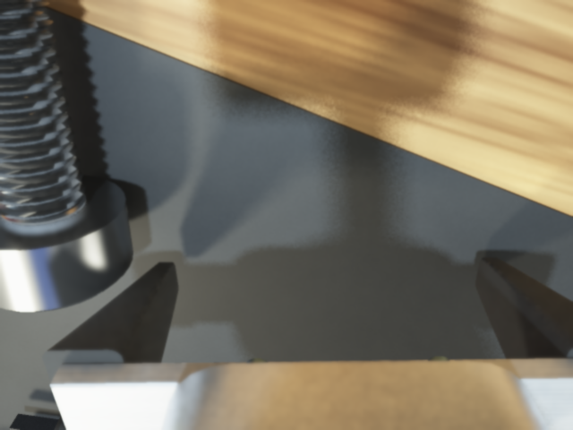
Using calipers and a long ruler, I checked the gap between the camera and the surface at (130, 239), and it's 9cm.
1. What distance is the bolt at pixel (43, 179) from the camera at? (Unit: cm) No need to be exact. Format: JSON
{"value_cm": 8}
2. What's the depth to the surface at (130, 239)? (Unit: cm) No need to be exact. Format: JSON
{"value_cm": 9}
